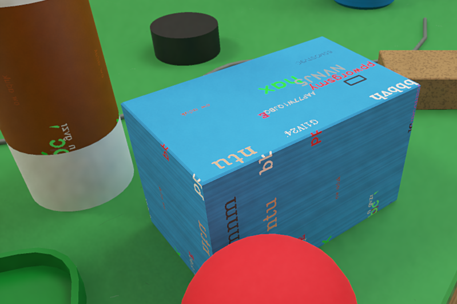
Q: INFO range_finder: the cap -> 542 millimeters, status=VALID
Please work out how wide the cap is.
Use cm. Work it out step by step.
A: Distance ≈ 54.2 cm (given)
Edge pixels: (152, 42), (218, 35)
Size in pixels = √((218 − 152)² + (42 − 35)²) = 66 px
Focal length ≈ 470 px
Real size = distance × size in pixels / focal length = 54.2 × 66 / 470 = 7.6 cm
